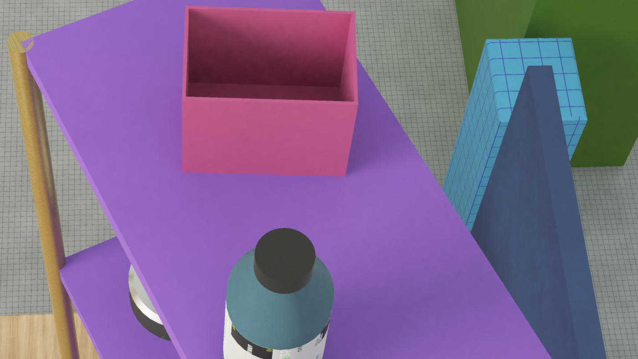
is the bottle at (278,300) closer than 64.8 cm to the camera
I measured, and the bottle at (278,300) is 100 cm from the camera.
No.

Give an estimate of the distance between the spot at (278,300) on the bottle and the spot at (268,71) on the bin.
29.3 cm.

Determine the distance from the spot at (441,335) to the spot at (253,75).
26.7 cm.

